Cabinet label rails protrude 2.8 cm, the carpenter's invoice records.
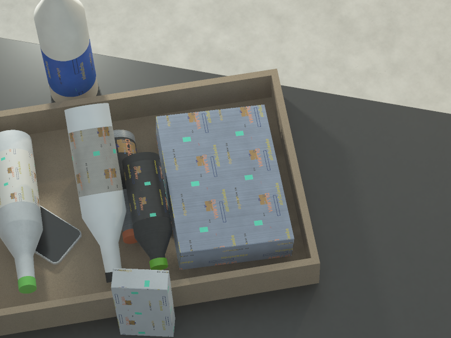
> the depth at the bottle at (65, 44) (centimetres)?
about 274 cm
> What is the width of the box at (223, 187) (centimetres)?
about 20 cm
